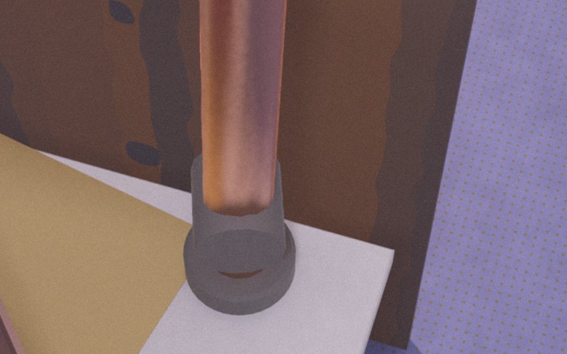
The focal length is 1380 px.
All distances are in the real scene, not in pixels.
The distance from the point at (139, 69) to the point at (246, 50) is 67.1 centimetres.
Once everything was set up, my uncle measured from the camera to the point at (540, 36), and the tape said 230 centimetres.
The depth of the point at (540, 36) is 230 centimetres.
